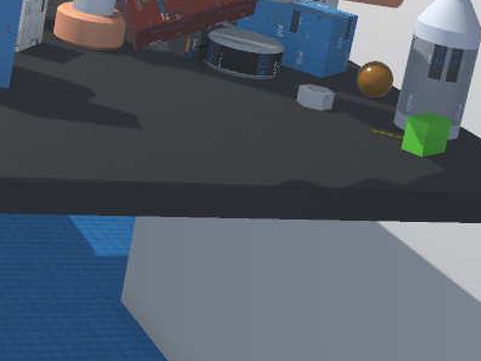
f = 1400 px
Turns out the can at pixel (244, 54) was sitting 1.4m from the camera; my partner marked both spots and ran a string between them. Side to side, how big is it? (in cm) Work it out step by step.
Distance from the camera = 140.0 cm (given)
Endpoints: (205, 46), (281, 61)
Size in pixels = √((281 - 205)² + (61 - 46)²) = 77 px
Actual size = distance from the camera · size in pixels / focal length = 140.0 · 77 / 1400 = 7.7 cm
